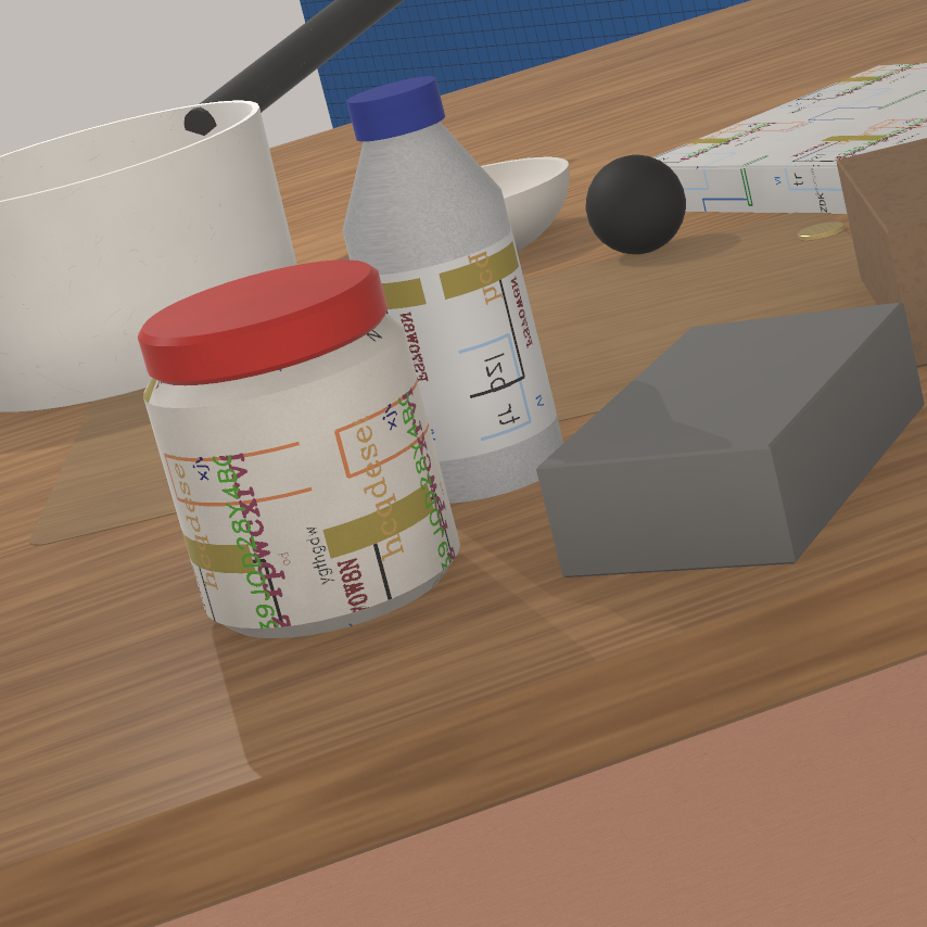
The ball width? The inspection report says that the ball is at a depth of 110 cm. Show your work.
Depth = 110.0 cm (given)
Edges: (591, 182), (680, 226)
Apparent size = sqrt((680 - 591)**2 + (226 - 182)**2) = 99 px
Focal length ~ 2590 px
True size = depth * apparent size / focal length = 110.0 * 99 / 2590 = 4.2 cm
